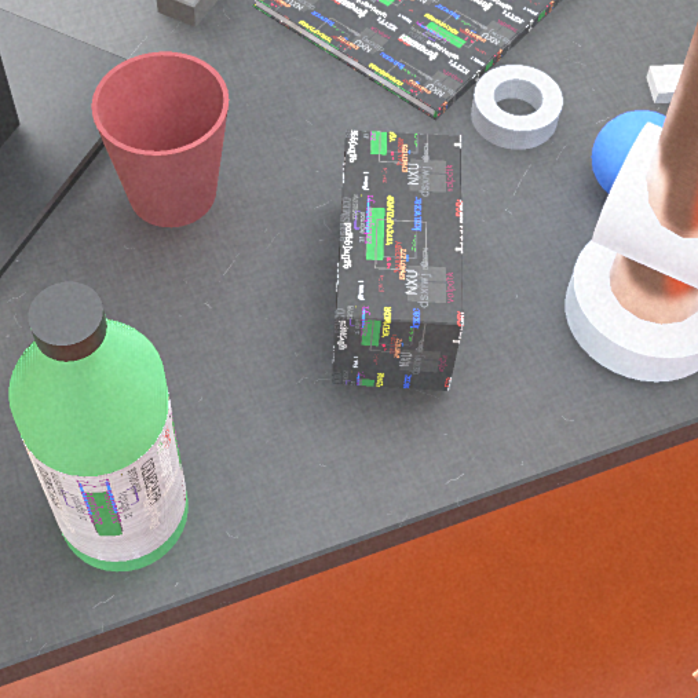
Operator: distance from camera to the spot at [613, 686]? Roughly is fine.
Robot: roughly 125 centimetres
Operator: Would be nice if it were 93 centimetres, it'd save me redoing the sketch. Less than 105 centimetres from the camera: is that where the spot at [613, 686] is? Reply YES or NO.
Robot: NO
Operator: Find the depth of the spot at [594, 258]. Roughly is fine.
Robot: roughly 70 centimetres
